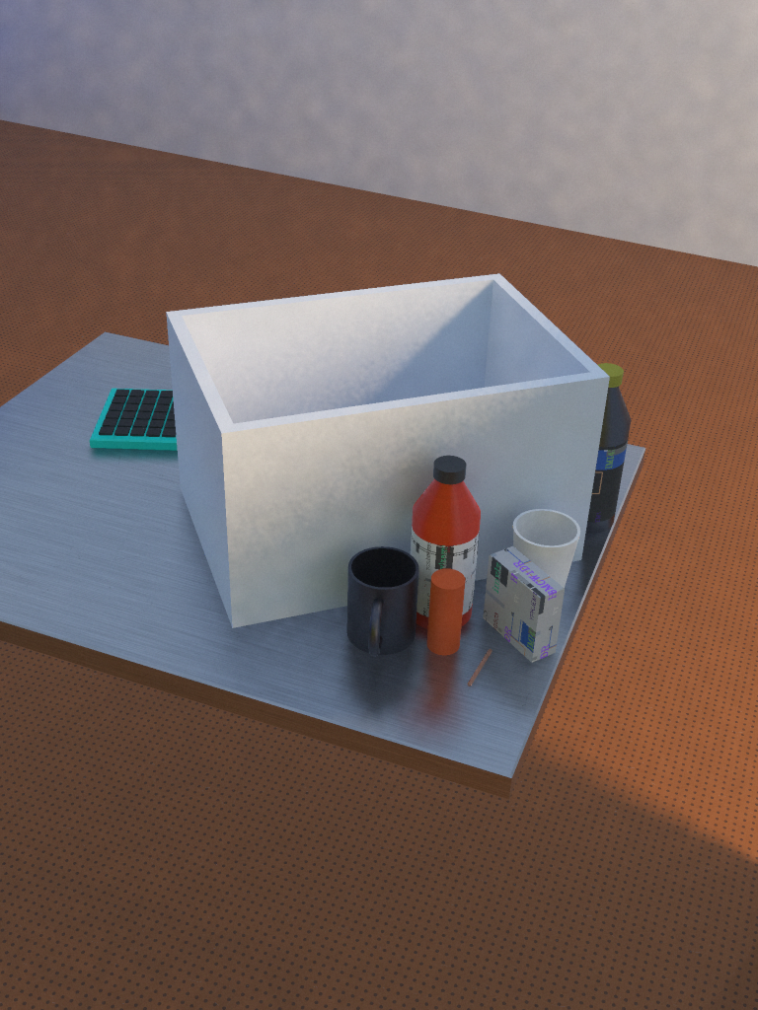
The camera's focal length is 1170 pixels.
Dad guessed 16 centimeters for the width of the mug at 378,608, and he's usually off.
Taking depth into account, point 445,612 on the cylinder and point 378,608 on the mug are 7 centimeters apart.
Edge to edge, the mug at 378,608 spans 6 centimeters.
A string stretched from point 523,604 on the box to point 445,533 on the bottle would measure 10 centimeters.
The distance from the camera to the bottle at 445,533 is 108 centimeters.
